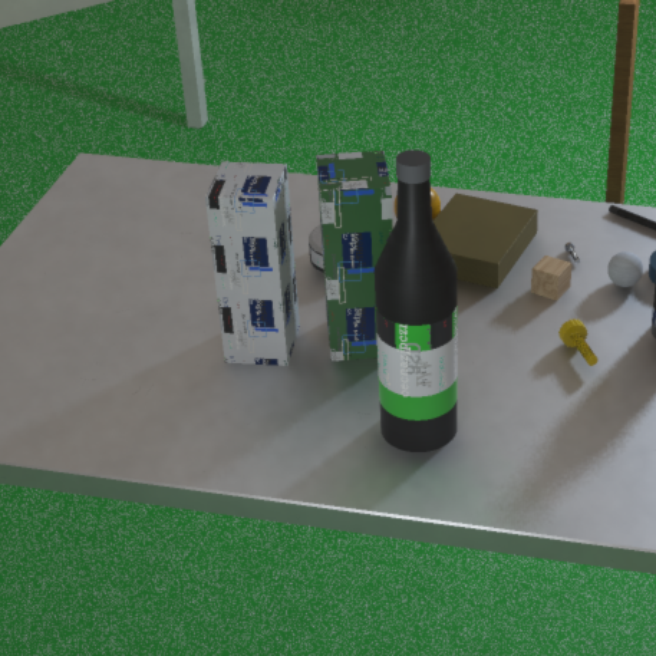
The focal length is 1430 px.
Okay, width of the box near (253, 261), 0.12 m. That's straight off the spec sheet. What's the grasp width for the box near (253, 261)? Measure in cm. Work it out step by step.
True span = 12.0 cm (given)
So the width is 12.0 cm.
